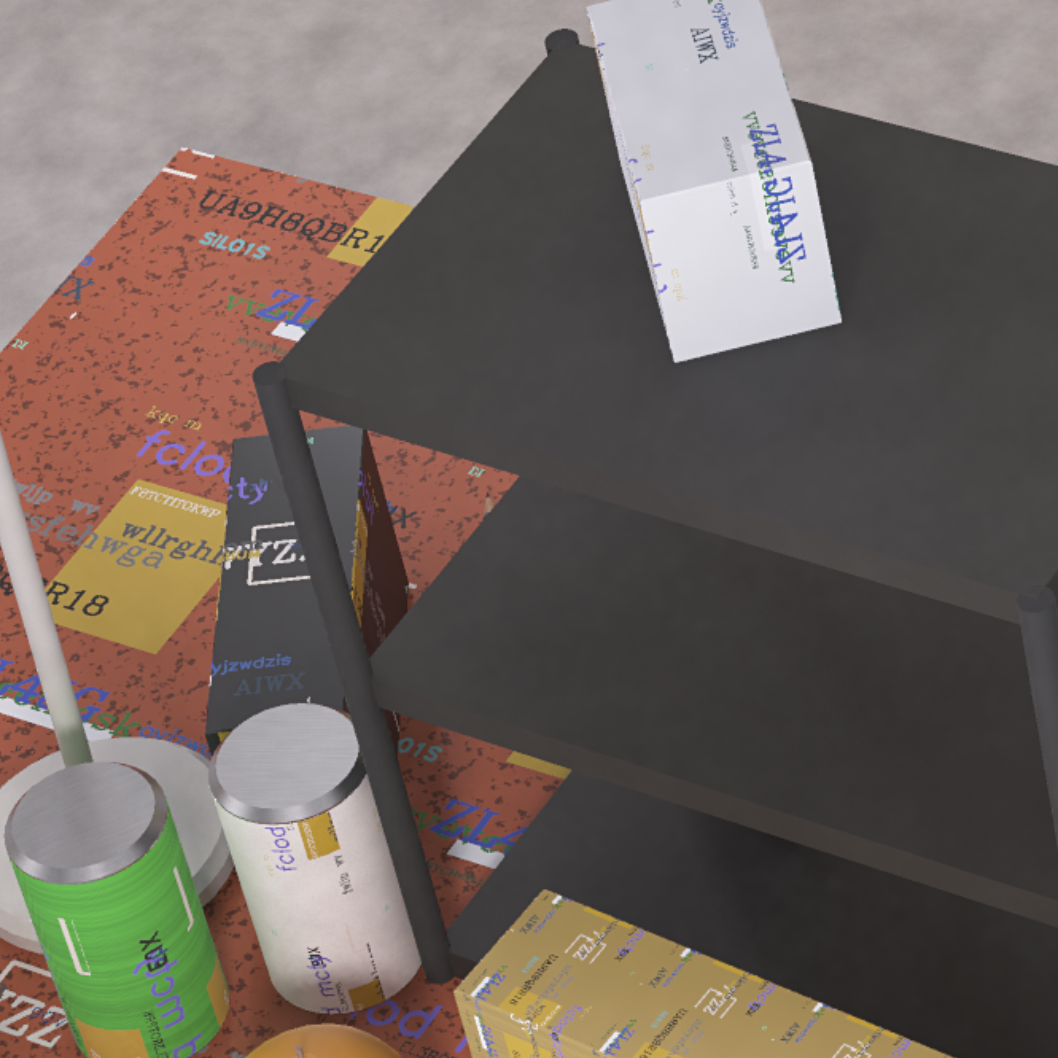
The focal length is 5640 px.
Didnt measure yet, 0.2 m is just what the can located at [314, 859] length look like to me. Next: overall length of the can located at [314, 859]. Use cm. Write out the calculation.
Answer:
Depth ~ 227.0 cm
Edges: (267, 709), (355, 1012)
Size in pixels = sqrt((355 - 267)**2 + (1012 - 709)**2) = 316 px
Actual size = depth * size in pixels / focal length = 227.0 * 316 / 5640 = 12.7 cm
